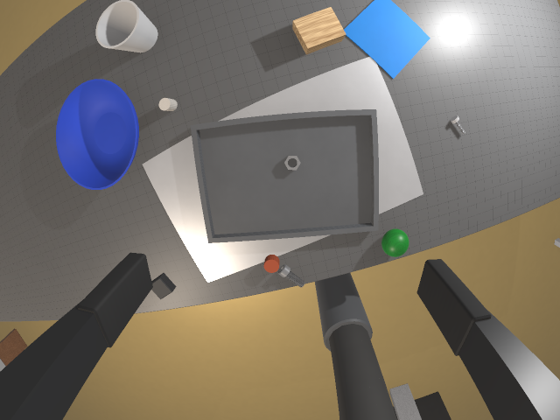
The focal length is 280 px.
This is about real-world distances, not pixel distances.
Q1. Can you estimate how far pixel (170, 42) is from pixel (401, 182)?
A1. Straight line: 0.401 metres.

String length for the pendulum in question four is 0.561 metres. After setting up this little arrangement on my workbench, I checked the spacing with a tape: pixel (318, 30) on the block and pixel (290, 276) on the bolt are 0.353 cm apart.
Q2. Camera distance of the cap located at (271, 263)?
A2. Close to 0.41 metres.

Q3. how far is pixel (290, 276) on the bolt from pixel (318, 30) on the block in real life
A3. It looks closer to 0.353 metres, so I'd double-check that 0.353 cm.

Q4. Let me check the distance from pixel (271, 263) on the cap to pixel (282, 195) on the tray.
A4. Approximately 0.103 metres.

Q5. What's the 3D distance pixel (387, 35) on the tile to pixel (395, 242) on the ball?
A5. Approximately 0.3 metres.

